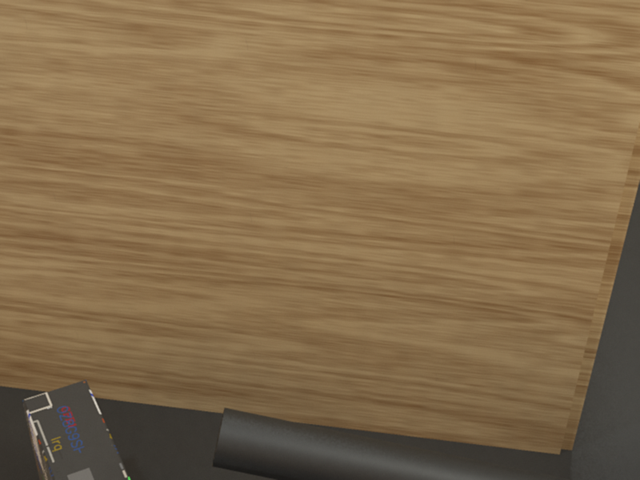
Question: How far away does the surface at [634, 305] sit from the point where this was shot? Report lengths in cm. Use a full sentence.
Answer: The camera sees the surface at [634, 305] at a depth of 65.8 centimeters.

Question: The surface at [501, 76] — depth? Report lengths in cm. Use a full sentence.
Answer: In camera coordinates, the surface at [501, 76] has a depth of 44.5 centimeters.

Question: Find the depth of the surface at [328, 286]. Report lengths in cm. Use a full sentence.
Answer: The depth of the surface at [328, 286] is 52.8 centimeters.

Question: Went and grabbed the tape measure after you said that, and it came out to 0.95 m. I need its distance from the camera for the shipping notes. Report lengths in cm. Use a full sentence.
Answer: The camera is separated from the surface at [328, 286] by 95 centimeters.

